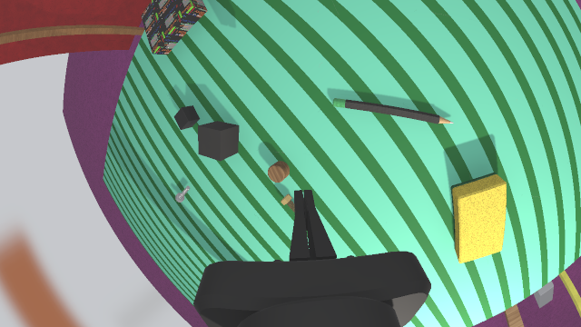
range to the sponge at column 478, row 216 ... 190 millimeters
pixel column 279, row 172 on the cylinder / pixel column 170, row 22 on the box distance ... 300 millimeters
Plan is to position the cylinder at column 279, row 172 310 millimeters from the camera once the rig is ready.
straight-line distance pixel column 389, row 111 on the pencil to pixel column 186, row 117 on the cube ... 294 millimeters
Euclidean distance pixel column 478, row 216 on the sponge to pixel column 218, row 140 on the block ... 350 millimeters
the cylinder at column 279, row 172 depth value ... 292 millimeters
